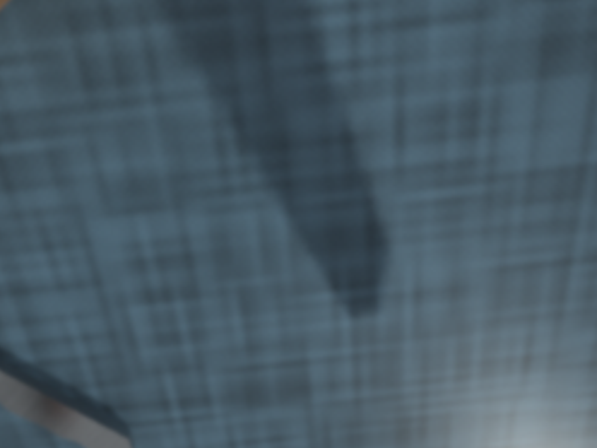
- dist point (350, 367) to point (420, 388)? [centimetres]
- 1.4 cm
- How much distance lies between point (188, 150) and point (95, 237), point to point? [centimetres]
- 2 cm
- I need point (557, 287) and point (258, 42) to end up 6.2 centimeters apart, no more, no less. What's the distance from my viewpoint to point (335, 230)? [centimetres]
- 10.2 cm
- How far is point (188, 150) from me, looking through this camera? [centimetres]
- 9.3 cm
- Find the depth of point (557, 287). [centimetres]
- 11.1 cm
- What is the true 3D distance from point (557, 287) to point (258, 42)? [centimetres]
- 6.1 cm
